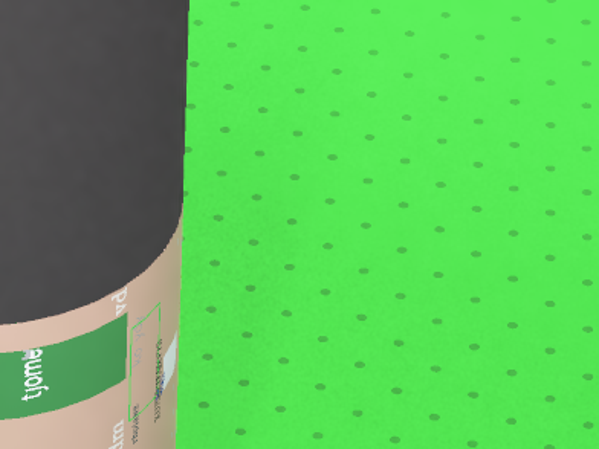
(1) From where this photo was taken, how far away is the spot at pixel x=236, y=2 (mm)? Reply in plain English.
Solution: The spot at pixel x=236, y=2 has a depth from the camera of 1485 mm.
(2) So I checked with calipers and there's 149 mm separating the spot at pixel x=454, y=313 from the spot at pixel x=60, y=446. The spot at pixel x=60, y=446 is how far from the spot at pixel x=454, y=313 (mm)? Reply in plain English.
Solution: A string stretched from the spot at pixel x=454, y=313 to the spot at pixel x=60, y=446 would measure 149 mm.
